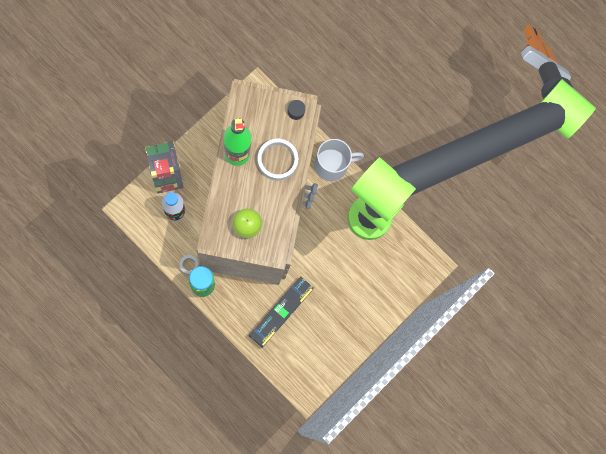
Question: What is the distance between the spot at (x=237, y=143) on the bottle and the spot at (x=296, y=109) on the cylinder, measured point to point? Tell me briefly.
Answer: About 0.22 metres, straight-line.

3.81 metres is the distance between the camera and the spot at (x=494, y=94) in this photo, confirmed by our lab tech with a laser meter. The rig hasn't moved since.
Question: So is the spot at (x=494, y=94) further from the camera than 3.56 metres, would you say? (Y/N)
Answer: Y

